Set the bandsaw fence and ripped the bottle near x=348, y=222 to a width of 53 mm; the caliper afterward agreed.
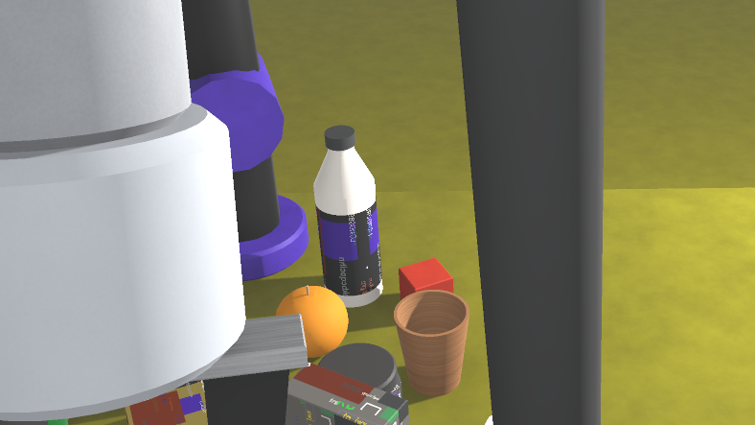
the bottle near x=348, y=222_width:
53 mm
